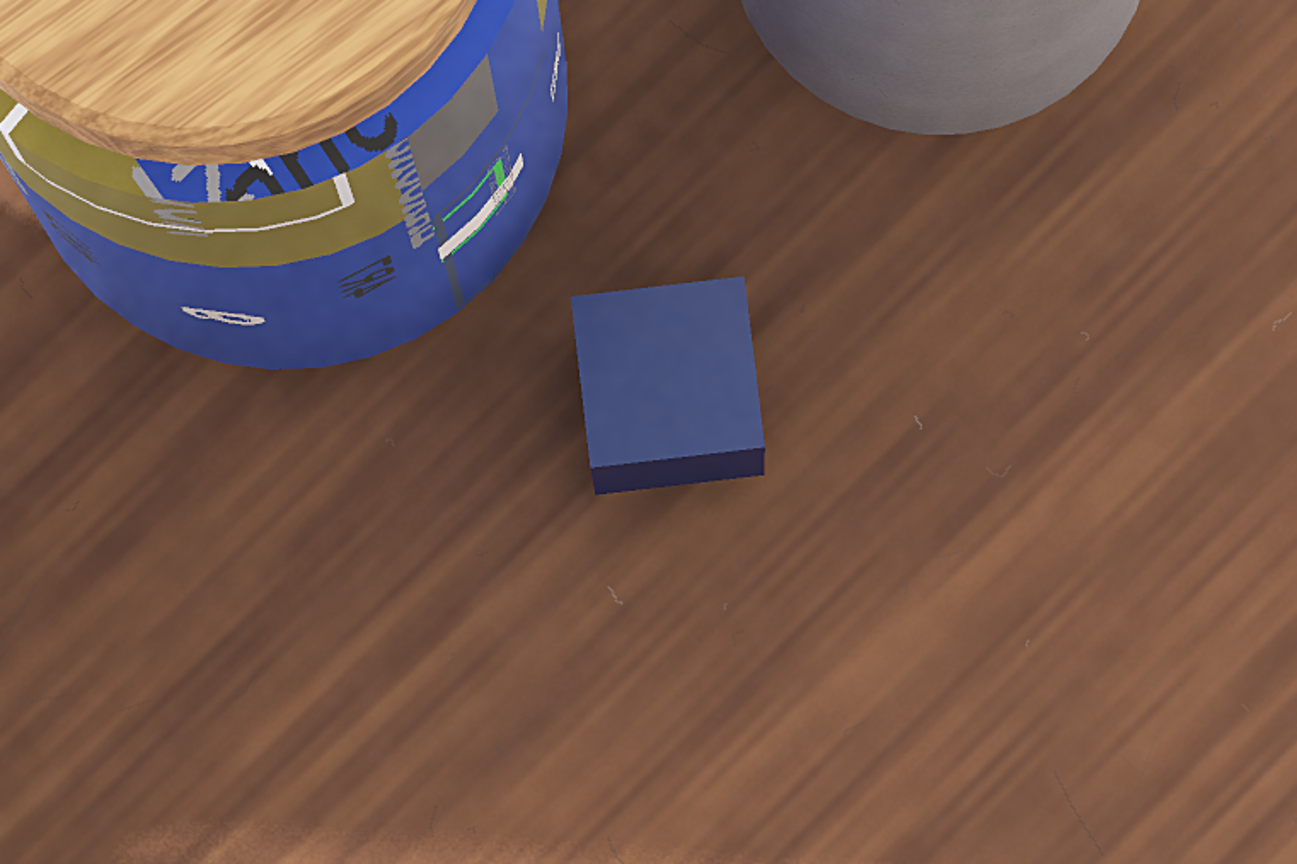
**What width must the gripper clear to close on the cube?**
2.6cm.

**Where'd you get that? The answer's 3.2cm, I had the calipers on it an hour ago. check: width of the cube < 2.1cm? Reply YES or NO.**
NO.

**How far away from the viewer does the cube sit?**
100.8cm.

